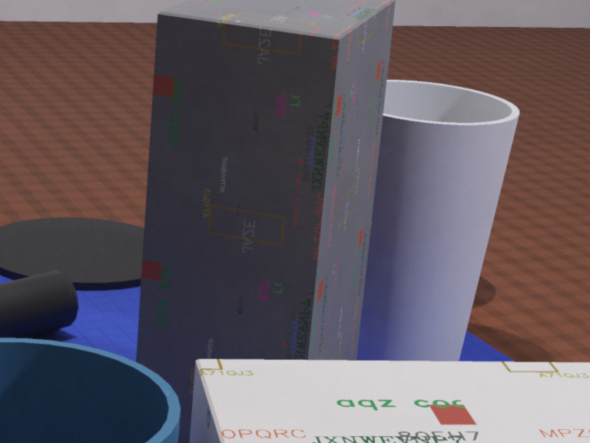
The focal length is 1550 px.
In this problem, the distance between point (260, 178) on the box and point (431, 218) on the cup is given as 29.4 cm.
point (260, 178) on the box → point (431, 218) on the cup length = 29.4 cm
